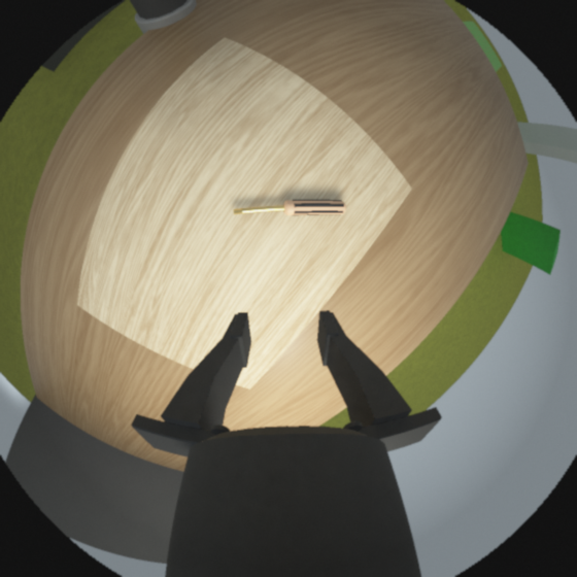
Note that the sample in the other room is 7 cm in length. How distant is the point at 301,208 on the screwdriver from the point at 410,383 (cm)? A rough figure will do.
270
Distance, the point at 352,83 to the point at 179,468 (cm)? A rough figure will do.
119
